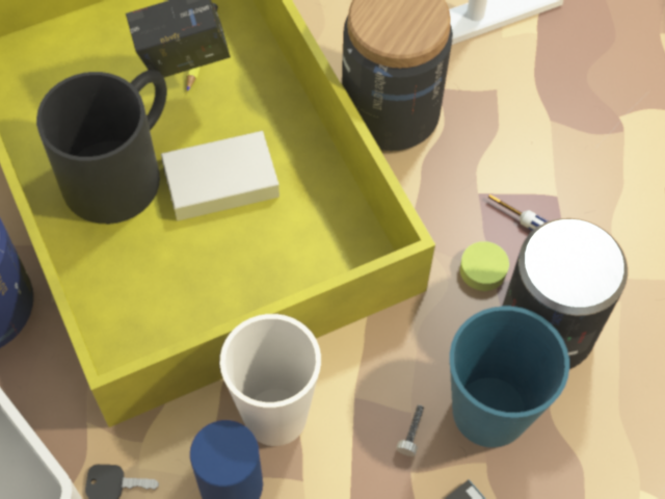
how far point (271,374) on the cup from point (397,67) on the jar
24.3 cm
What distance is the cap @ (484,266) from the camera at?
89.1 cm
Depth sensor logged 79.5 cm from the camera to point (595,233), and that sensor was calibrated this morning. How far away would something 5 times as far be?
397.5 cm
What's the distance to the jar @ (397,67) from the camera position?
85.5 cm
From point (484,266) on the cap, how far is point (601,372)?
11.7 cm
